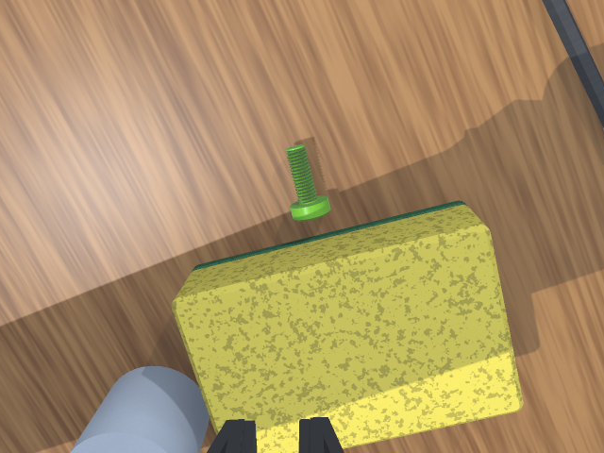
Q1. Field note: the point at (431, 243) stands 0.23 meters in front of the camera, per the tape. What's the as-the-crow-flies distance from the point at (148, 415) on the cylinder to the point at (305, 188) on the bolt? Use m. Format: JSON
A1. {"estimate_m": 0.12}

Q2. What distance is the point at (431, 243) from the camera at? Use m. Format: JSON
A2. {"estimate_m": 0.23}

